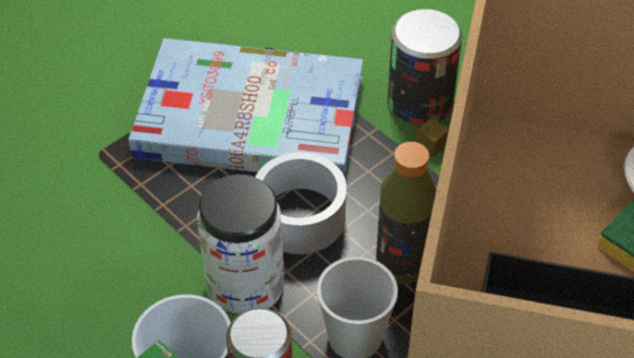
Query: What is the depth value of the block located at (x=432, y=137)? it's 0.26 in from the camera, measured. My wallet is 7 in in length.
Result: It looks closer to 46.4 in, so I'd double-check that 0.26 in.
